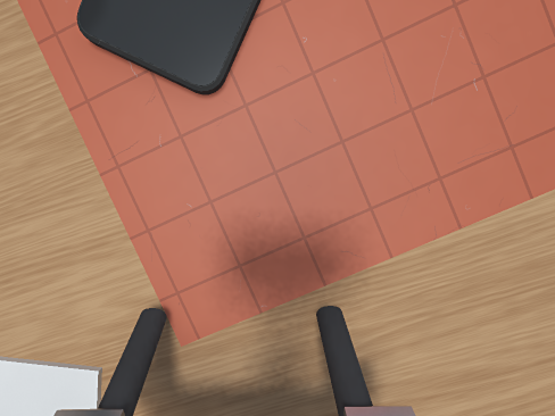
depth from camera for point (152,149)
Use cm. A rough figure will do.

16 cm

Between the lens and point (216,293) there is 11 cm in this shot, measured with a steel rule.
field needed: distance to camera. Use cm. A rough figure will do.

11 cm

